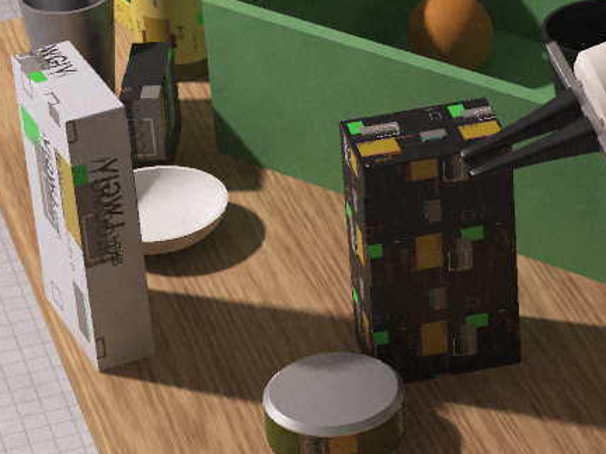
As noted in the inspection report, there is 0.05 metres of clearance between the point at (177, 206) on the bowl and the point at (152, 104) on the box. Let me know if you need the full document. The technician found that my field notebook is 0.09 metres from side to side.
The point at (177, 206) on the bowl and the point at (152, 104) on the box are 0.05 metres apart.
